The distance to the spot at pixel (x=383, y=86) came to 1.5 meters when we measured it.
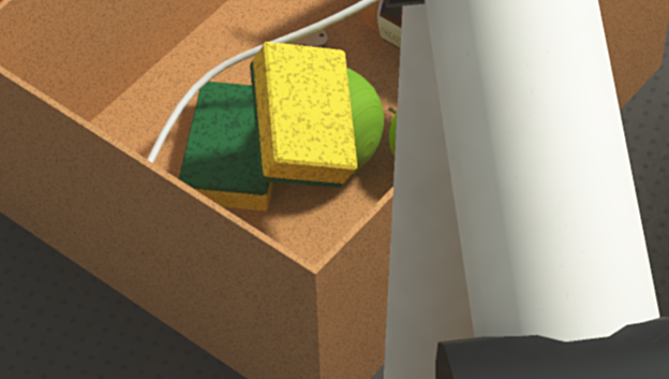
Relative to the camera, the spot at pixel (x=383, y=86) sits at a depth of 1.5 meters.
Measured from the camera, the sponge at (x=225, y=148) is 1.4 meters away.
